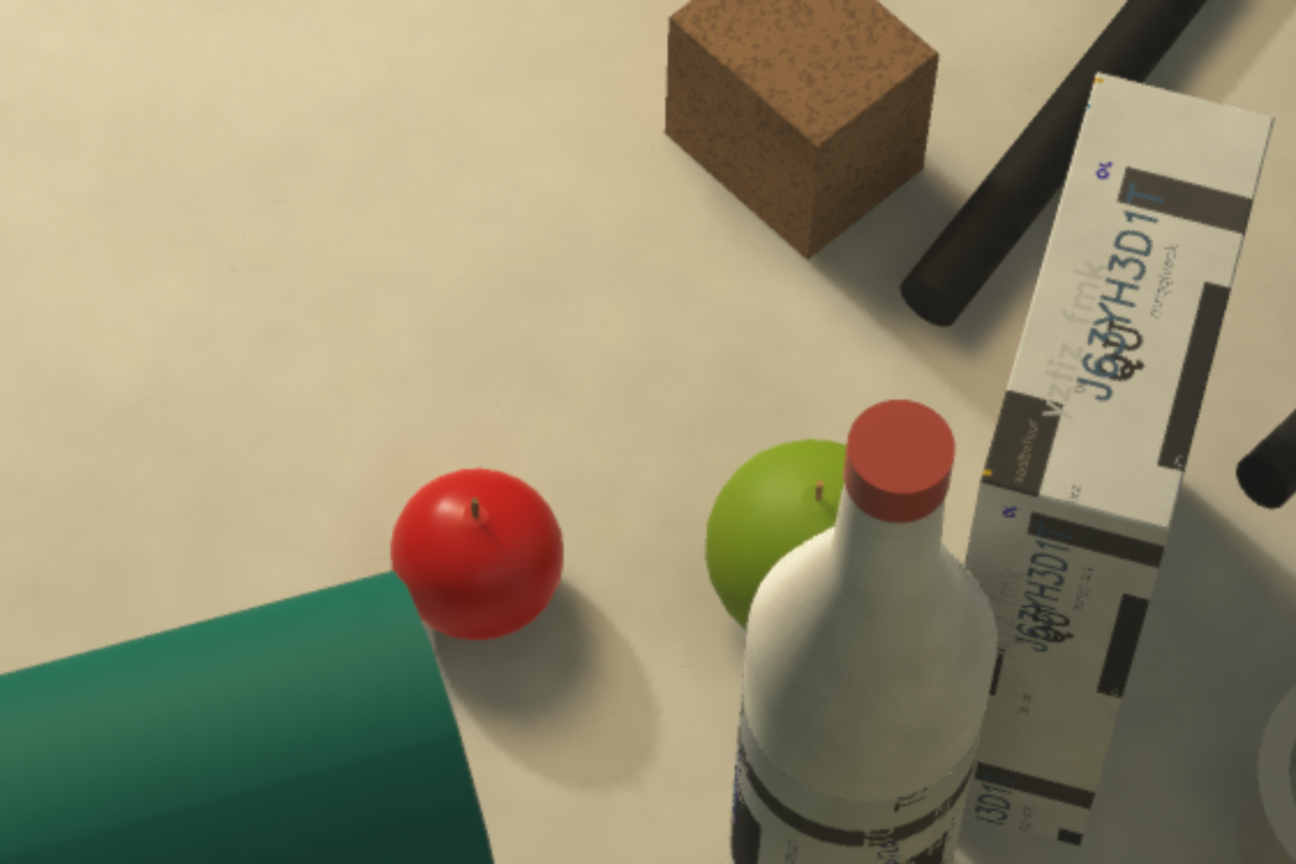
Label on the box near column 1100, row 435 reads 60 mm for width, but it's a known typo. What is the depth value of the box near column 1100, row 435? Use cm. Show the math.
Actual size ~ 5.7 cm
Opposite edges: (995, 435), (1178, 482)
Size in the image = sqrt((1178 - 995)**2 + (482 - 435)**2) = 189 px
Focal length ~ 3800 px
Depth = focal length * actual size / size in the image = 3800 * 5.7 / 189 = 114.6 cm
